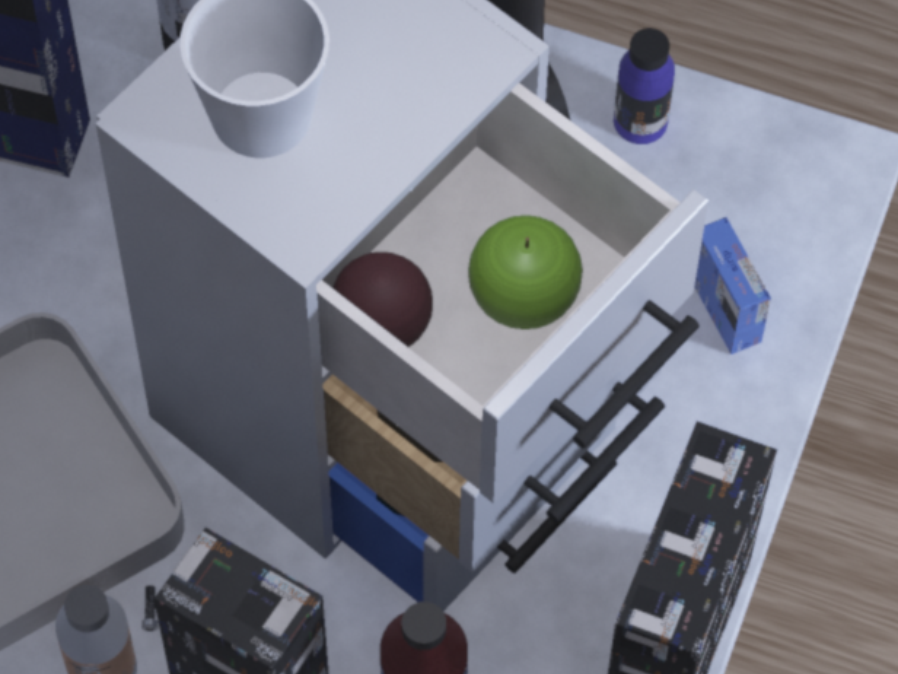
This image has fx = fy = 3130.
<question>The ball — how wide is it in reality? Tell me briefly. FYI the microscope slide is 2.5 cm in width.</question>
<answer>About 6 cm across.</answer>
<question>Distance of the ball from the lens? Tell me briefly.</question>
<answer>Maybe 199 cm.</answer>
